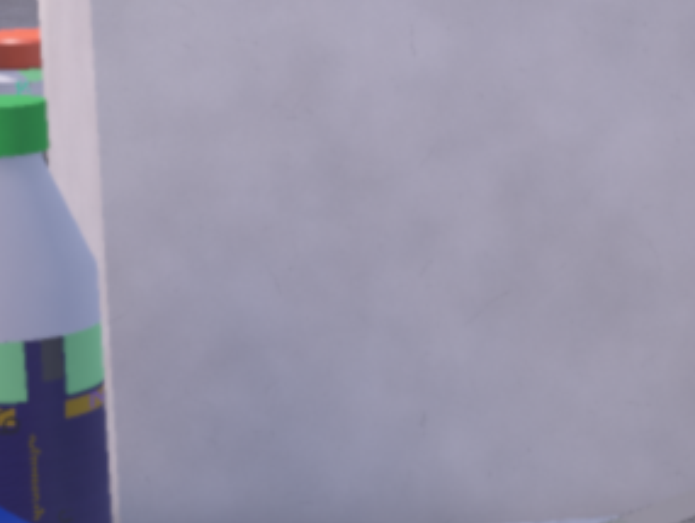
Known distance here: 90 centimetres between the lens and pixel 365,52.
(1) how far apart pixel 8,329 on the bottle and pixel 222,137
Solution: 14.2 centimetres
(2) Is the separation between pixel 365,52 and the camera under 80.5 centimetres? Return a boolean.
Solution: false
